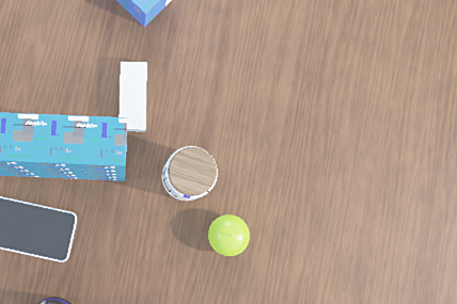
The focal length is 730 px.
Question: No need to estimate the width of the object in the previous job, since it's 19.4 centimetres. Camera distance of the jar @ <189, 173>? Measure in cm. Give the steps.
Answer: Physical size ≈ 8.5 cm
Opposite edges: (169, 194), (209, 154)
Size in the image = √((209 − 169)² + (194 − 154)²) = 57 px
Distance = focal length × physical size ÷ size in the image = 730 × 8.5 ÷ 57 = 108.9 cm
